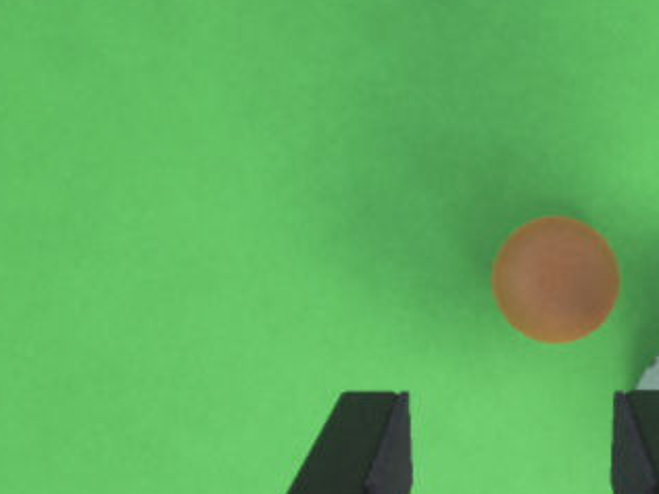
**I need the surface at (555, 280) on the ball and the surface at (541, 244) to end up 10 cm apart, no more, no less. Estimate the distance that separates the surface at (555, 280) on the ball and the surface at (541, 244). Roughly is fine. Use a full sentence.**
Going straight from the surface at (555, 280) on the ball to the surface at (541, 244) covers 1 cm.

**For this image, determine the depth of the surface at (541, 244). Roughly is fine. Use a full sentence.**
Relative to the camera, the surface at (541, 244) sits at a depth of 19 cm.

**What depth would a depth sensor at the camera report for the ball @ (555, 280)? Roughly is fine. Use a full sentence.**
The ball @ (555, 280) sits 18 cm from the camera.

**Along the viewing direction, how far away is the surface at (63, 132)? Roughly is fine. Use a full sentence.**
In camera coordinates, the surface at (63, 132) has a depth of 26 cm.

